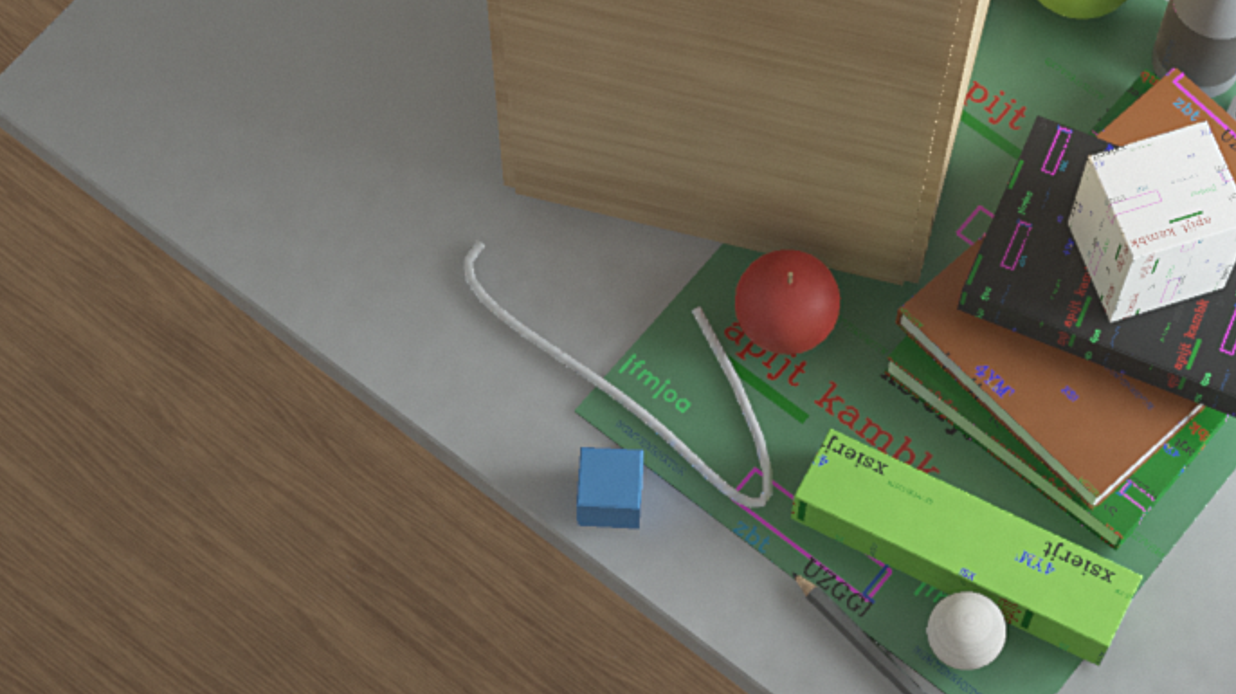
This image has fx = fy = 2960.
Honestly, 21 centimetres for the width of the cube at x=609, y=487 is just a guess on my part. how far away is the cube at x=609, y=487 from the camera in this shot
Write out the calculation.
True size ≈ 3.4 cm
Edges: (579, 486), (640, 489)
Size in pixels = √((640 - 579)² + (489 - 486)²) = 61 px
Depth = focal length × true size / size in pixels = 2960 × 3.4 / 61 = 165.0 cm
